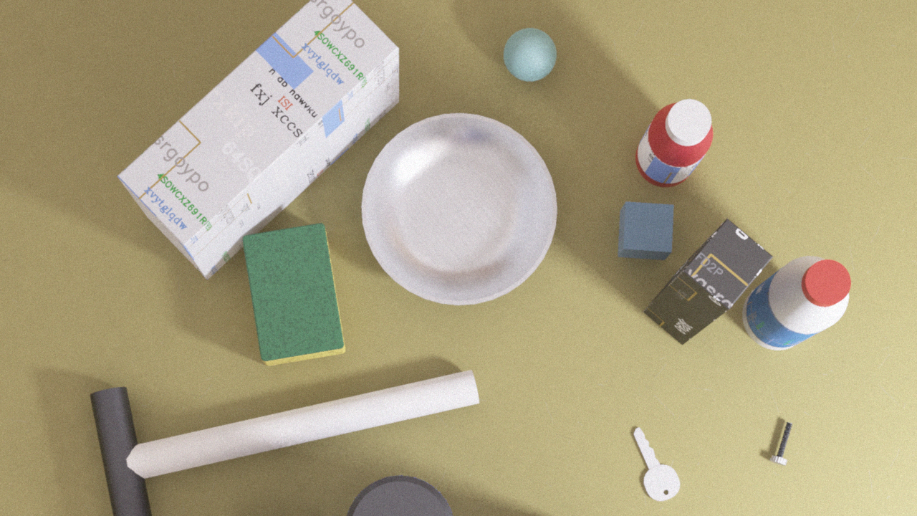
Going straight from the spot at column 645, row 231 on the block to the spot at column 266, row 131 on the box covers 29.4 centimetres.
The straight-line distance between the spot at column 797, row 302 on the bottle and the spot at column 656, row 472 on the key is 18.7 centimetres.
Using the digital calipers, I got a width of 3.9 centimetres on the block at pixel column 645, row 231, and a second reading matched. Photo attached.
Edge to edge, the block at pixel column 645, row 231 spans 3.9 centimetres.
